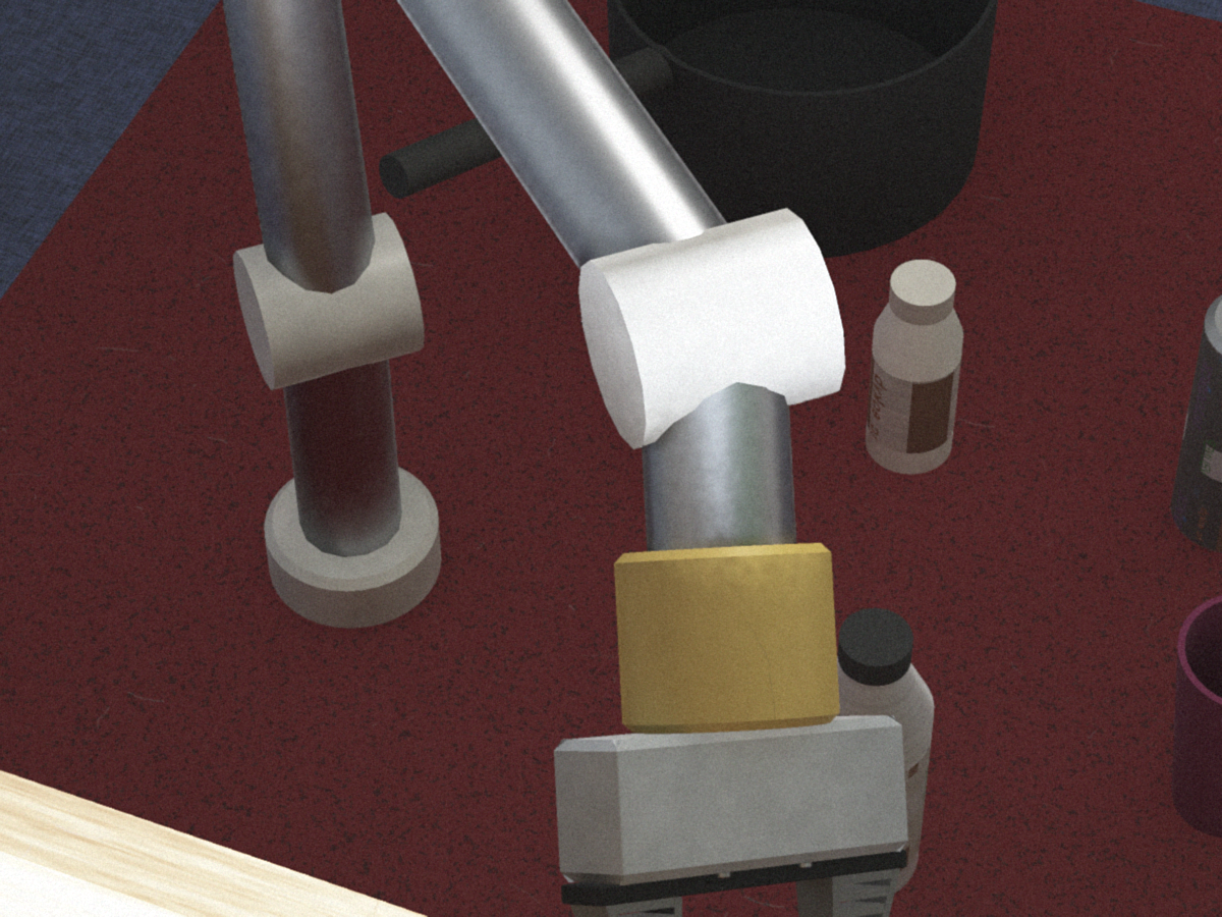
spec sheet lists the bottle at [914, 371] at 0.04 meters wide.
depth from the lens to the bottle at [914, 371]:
1.45 meters
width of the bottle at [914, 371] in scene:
0.04 meters
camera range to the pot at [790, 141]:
1.54 meters
